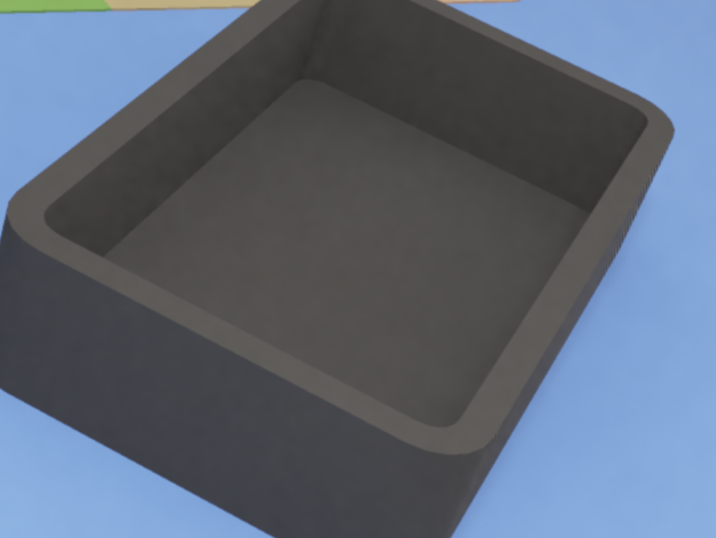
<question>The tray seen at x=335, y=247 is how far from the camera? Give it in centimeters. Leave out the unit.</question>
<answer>45.9</answer>
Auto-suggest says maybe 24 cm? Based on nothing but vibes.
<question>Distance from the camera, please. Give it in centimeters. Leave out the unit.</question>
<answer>45.9</answer>
